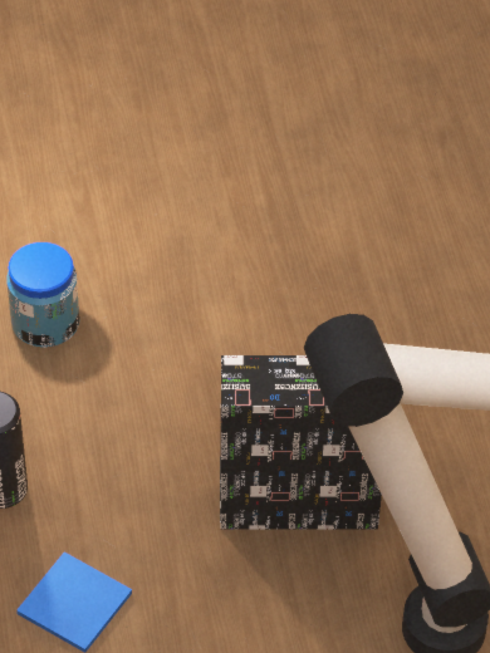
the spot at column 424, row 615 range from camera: 7.3 feet.
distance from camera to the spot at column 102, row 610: 7.4 feet.
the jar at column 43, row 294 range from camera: 7.9 feet.
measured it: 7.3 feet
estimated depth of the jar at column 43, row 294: 7.3 feet.
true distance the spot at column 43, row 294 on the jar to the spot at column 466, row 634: 1.7 feet.
